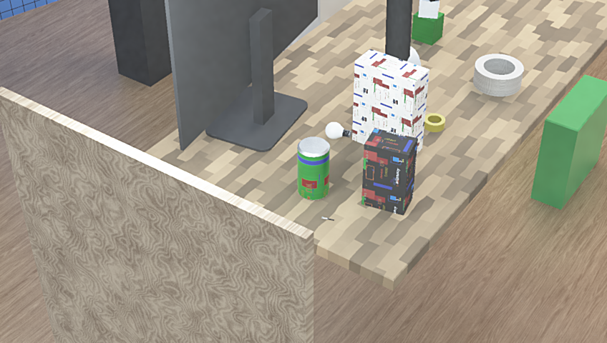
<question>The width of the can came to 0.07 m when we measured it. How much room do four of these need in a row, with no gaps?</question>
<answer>0.28 m</answer>
